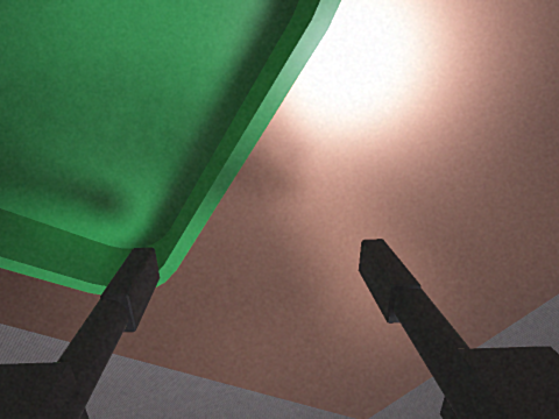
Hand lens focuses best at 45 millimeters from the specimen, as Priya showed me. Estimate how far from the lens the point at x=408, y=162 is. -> approximately 172 millimeters
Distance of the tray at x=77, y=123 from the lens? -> approximately 126 millimeters
